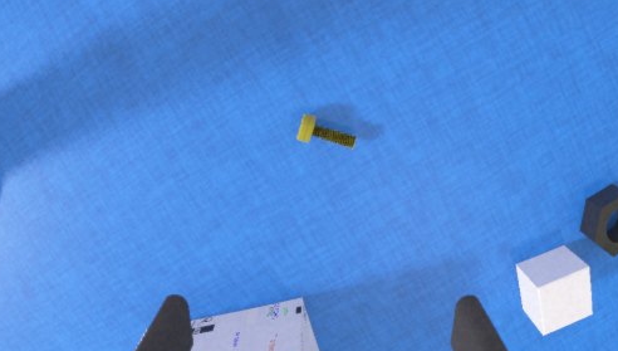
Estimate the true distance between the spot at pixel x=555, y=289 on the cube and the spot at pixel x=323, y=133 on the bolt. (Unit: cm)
~16.6 centimetres
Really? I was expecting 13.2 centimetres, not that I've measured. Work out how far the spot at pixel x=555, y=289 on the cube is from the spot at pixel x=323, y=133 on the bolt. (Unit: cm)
~16.6 centimetres
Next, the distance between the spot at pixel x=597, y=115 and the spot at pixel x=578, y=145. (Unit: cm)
~2.3 centimetres
